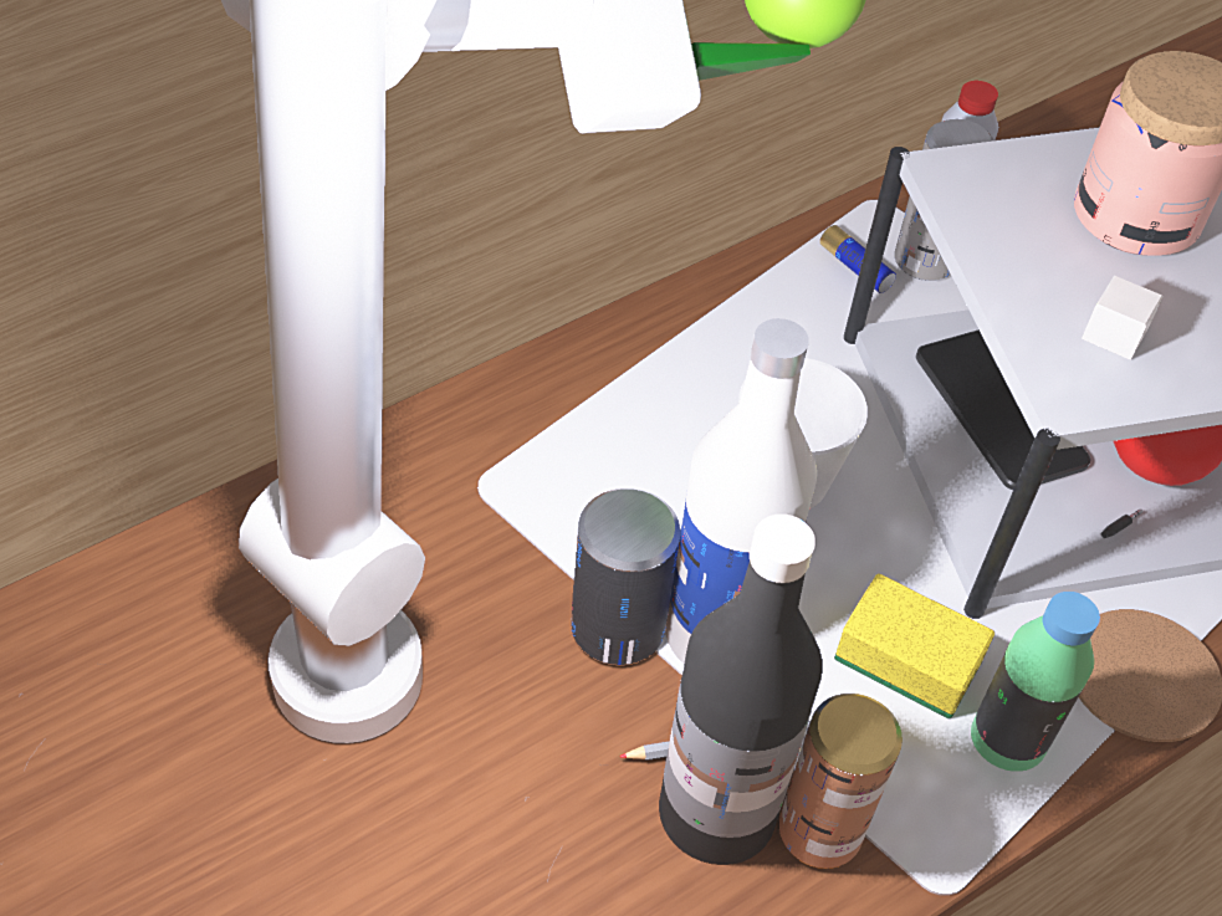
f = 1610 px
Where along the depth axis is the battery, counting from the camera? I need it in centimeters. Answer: 133.4 centimetres
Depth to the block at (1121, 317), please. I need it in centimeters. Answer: 100.7 centimetres
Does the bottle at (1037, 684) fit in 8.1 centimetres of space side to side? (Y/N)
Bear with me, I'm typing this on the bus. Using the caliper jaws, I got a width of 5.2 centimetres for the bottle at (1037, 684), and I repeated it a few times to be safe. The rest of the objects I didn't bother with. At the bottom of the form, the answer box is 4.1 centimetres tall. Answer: Y
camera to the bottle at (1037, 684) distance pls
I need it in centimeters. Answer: 102.2 centimetres
